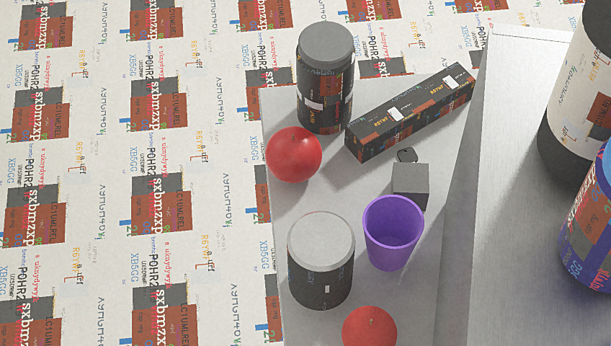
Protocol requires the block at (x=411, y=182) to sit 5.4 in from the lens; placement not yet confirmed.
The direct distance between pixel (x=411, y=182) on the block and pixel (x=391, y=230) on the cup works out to 2.4 in.
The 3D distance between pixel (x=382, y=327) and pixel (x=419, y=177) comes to 8.1 in.
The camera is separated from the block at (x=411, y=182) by 42.9 in.
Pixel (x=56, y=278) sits 79.2 in from the camera.
